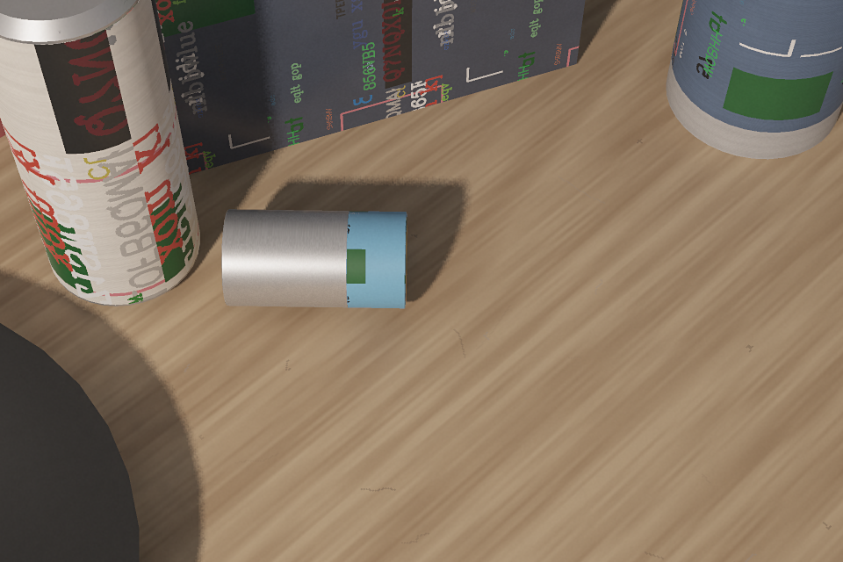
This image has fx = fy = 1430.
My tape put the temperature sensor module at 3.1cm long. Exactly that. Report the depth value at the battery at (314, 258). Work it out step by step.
Real size ≈ 6.1 cm
Opposite edges: (221, 257), (406, 260)
Size in the image = √((406 − 221)² + (260 − 257)²) = 185 px
Distance = focal length × real size / size in the image = 1430 × 6.1 / 185 = 47.2 cm
